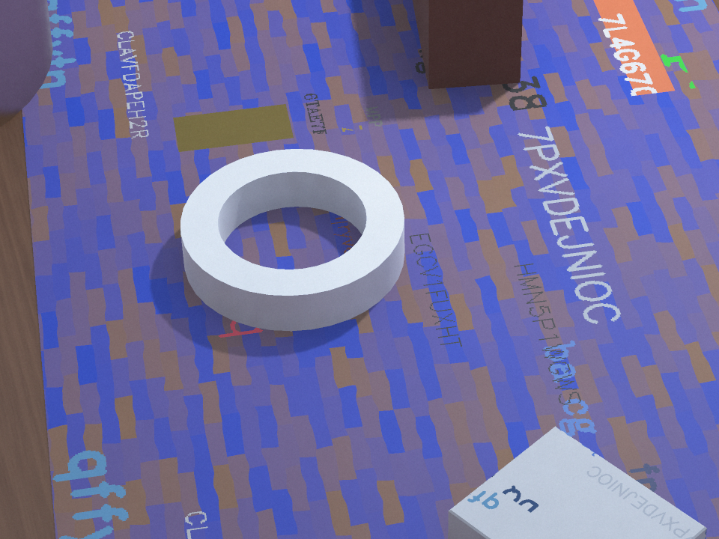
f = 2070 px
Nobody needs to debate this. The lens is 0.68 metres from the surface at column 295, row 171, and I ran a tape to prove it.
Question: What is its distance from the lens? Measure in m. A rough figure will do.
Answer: 0.68

